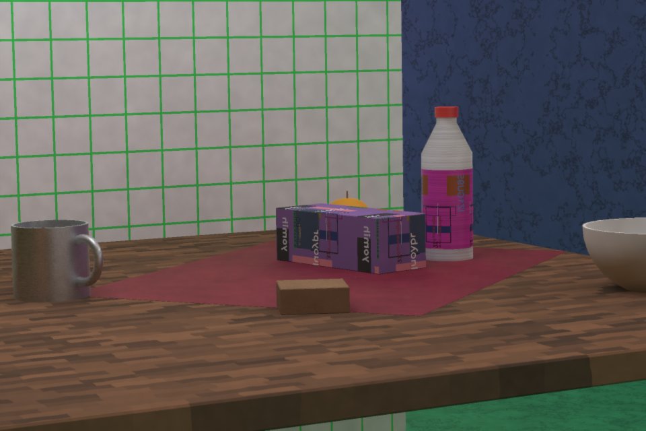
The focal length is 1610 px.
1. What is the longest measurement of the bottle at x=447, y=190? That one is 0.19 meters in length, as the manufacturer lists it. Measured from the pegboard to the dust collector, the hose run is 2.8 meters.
0.19 meters
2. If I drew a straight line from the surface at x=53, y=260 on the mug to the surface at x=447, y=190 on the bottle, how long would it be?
0.52 meters
